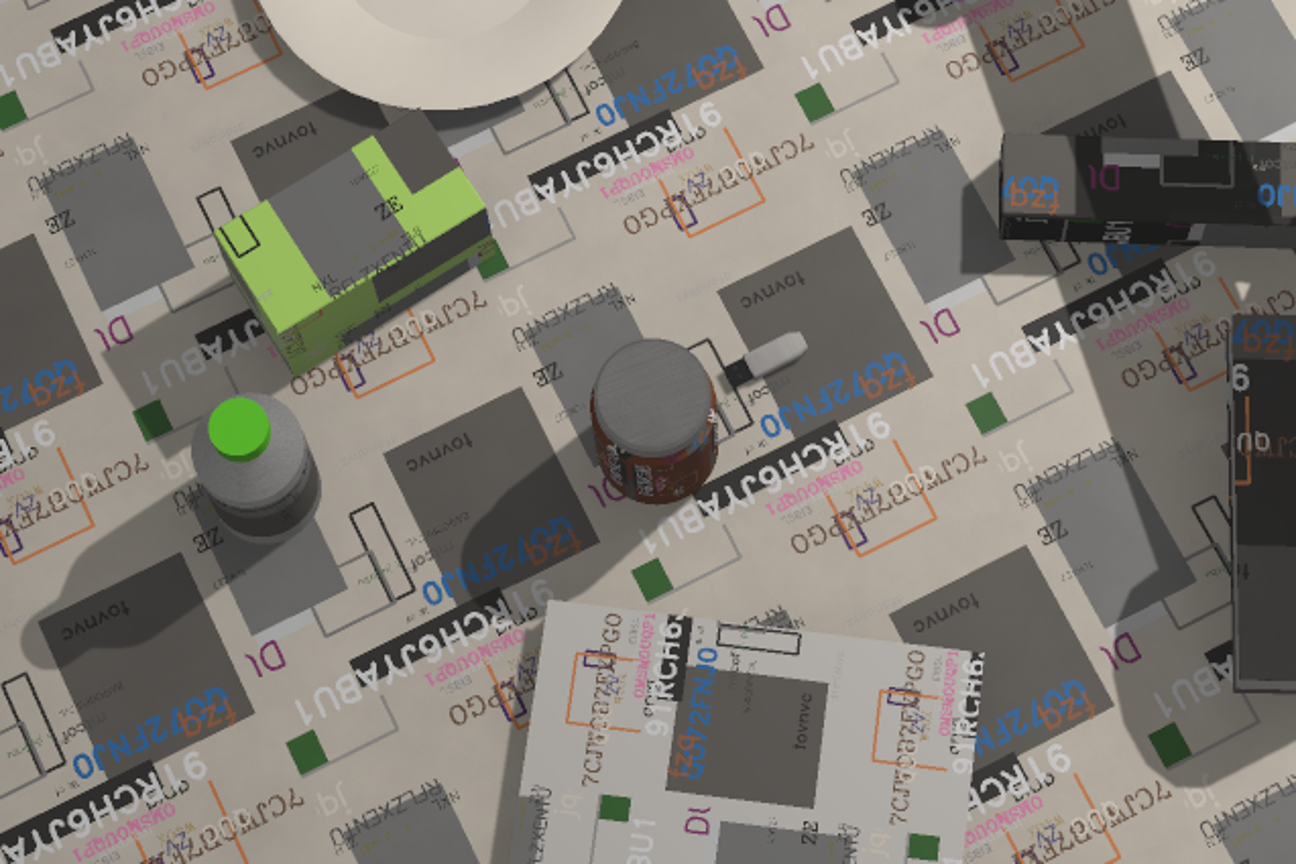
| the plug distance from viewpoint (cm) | 209 |
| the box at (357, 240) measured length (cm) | 13 |
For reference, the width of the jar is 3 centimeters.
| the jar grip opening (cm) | 3 |
